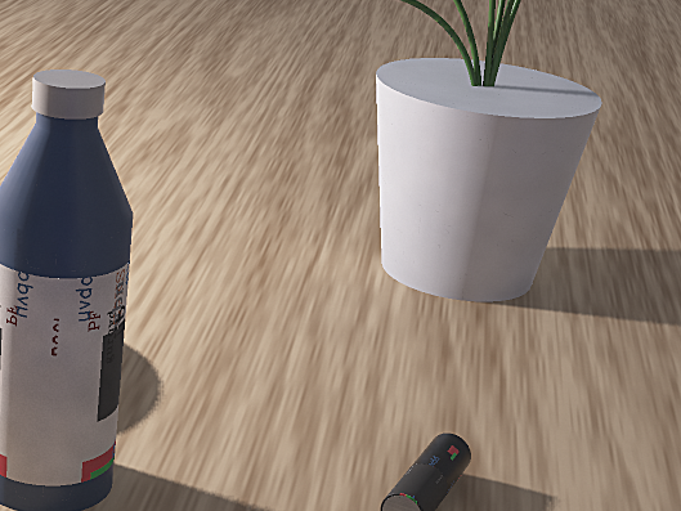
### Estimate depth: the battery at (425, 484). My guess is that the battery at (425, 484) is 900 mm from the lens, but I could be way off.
661 mm

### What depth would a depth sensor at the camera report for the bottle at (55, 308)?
593 mm

